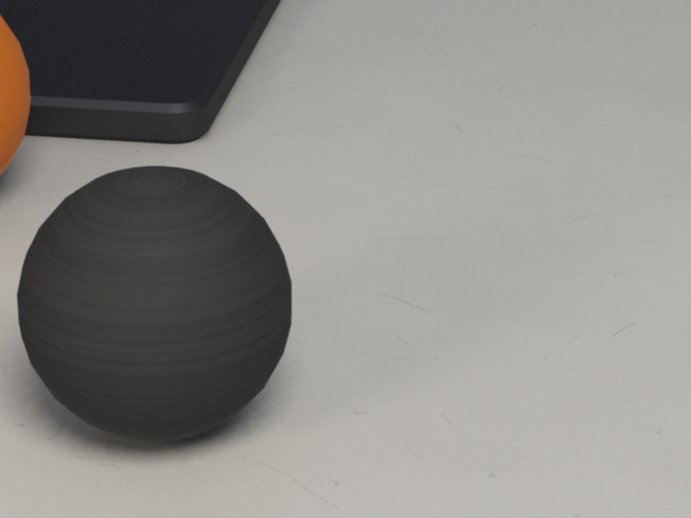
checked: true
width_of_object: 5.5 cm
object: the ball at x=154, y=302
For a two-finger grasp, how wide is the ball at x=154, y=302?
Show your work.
Real size ≈ 5.5 cm, as given
So the width is 5.5 cm.
